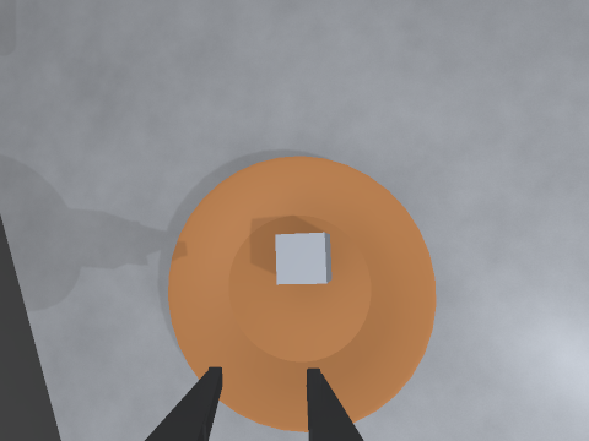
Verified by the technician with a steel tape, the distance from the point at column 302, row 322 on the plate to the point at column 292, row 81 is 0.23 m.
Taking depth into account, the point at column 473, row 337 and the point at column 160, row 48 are 0.41 m apart.
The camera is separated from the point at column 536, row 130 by 0.32 m.
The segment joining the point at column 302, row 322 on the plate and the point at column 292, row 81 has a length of 0.23 m.
